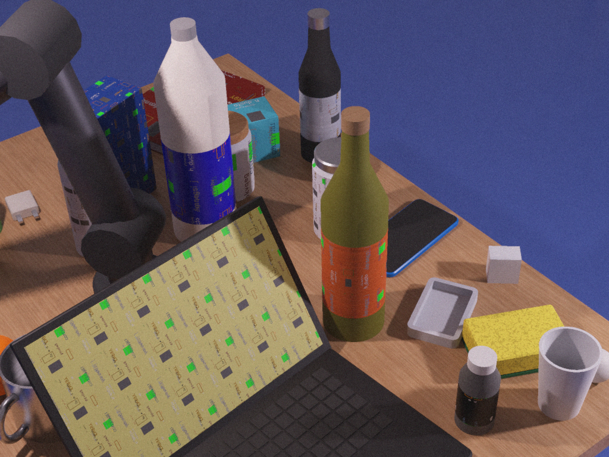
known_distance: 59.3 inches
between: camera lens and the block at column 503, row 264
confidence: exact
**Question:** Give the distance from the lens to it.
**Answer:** The block at column 503, row 264 sits 59.3 inches from the camera.

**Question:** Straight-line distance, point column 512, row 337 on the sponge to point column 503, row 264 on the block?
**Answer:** A straight line from point column 512, row 337 on the sponge to point column 503, row 264 on the block would be 6.1 inches long.

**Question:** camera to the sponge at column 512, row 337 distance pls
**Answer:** Seen from the camera, the sponge at column 512, row 337 lies at a depth of 54.6 inches.

